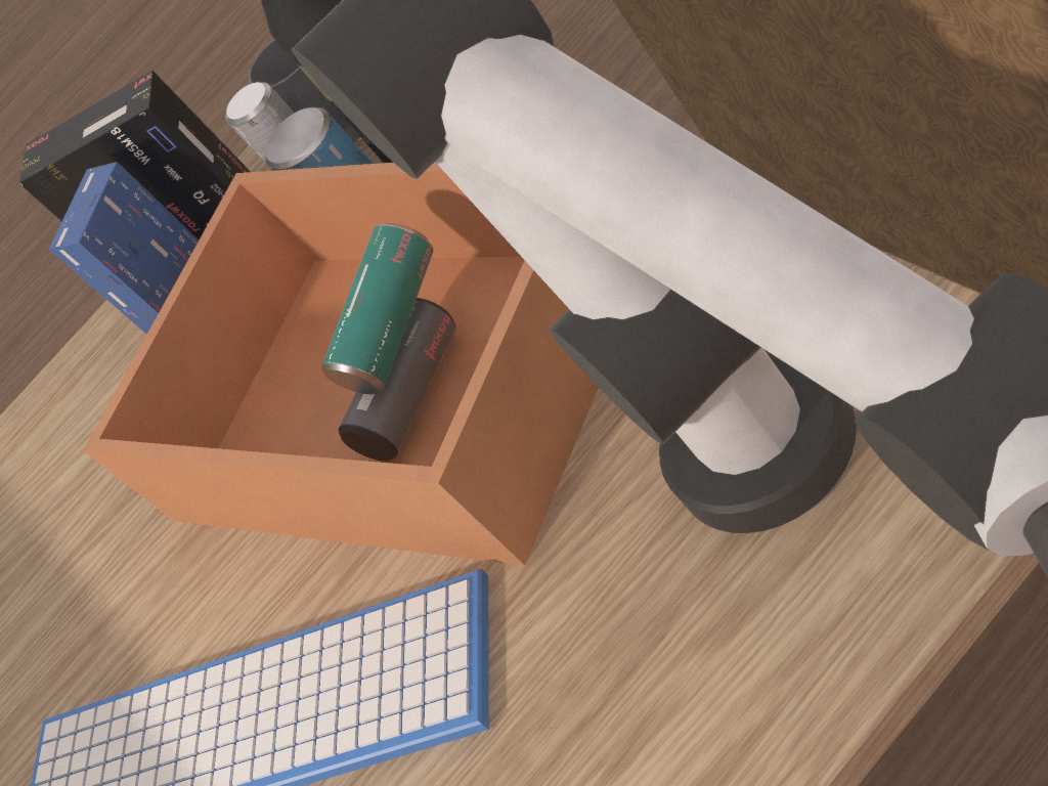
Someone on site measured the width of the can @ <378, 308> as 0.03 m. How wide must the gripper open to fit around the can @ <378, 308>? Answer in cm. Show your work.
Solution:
Physical size = 3.0 cm (given)
So the width is 3.0 cm.
